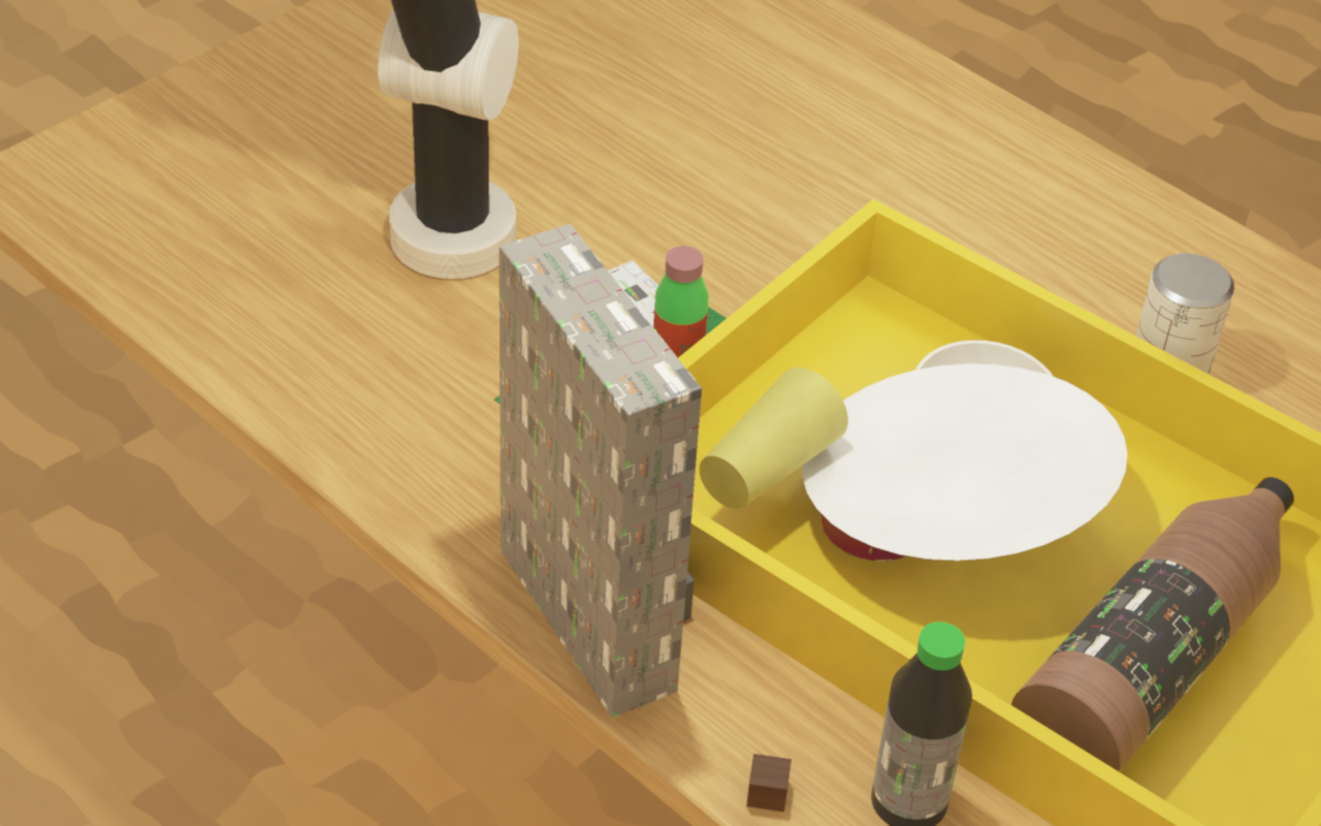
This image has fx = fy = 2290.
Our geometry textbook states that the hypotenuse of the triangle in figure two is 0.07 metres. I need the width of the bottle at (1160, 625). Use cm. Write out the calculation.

Depth ≈ 164.6 cm
Edges: (1124, 574), (1218, 652)
Apparent size = √((1218 − 1124)² + (652 − 574)²) = 122 px
Real size = depth × apparent size / focal length = 164.6 × 122 / 2290 = 8.8 cm
